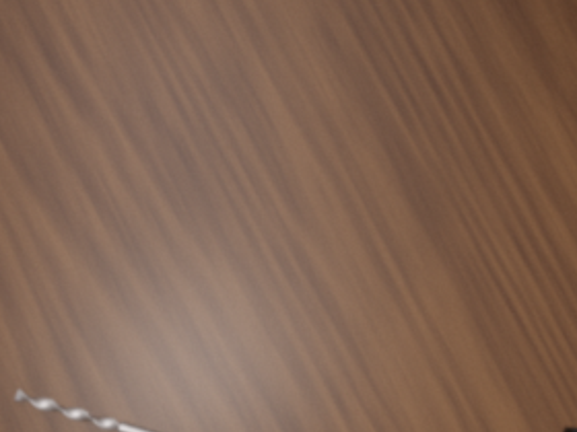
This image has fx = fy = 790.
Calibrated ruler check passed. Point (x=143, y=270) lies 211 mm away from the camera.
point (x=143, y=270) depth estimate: 211 mm
